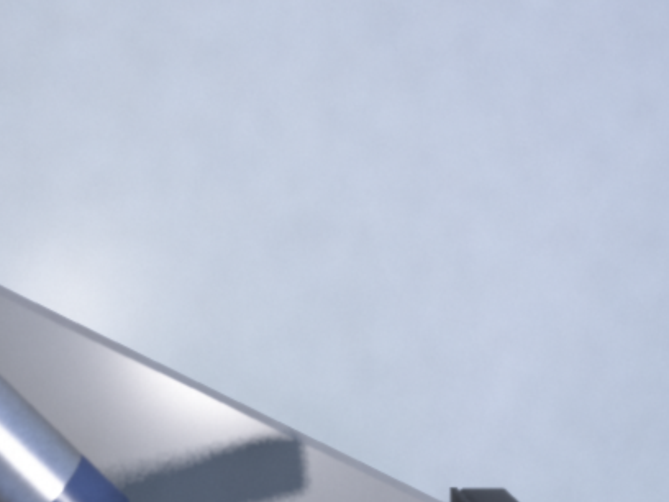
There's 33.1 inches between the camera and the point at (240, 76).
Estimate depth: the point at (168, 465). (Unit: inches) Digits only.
6.8

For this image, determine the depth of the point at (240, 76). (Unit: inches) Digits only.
33.1

